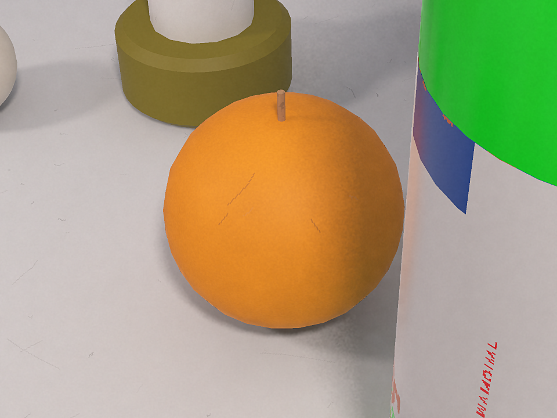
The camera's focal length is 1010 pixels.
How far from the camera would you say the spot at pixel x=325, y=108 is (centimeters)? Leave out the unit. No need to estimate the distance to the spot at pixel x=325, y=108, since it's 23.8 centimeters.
23.8

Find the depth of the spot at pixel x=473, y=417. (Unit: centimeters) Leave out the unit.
15.1

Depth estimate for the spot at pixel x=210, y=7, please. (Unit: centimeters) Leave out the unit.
30.6

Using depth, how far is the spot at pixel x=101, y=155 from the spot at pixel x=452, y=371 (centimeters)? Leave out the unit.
18.7

